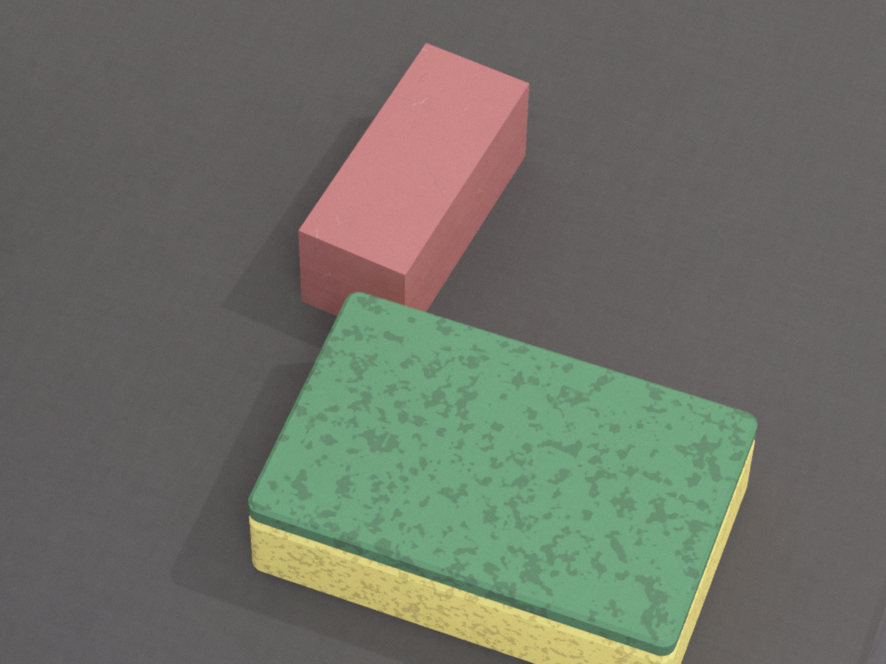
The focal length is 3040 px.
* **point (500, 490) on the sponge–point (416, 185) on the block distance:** 8.8cm
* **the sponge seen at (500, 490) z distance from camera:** 67.8cm
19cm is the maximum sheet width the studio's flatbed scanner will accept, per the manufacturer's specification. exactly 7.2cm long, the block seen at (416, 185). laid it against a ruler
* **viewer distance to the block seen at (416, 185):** 72.5cm
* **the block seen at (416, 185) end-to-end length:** 7.2cm
